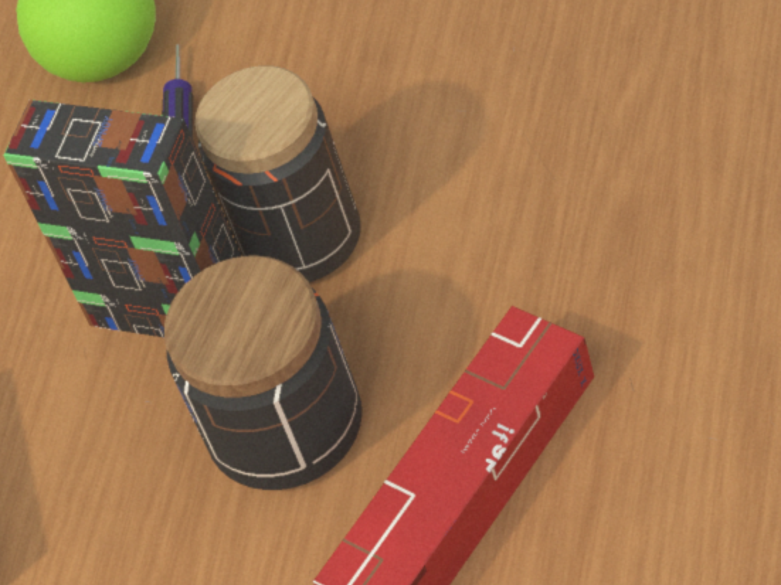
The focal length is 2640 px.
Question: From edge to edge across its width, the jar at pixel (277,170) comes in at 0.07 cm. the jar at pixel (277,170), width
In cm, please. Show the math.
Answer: 0.07 cm can't be right, so I'll go by the picture.
Depth ≈ 143.7 cm
Opposite edges: (217, 197), (337, 153)
Apparent size = √((337 - 217)² + (197 - 153)²) = 128 px
True size = depth · apparent size / focal length = 143.7 · 128 / 2640 = 7.0 cm
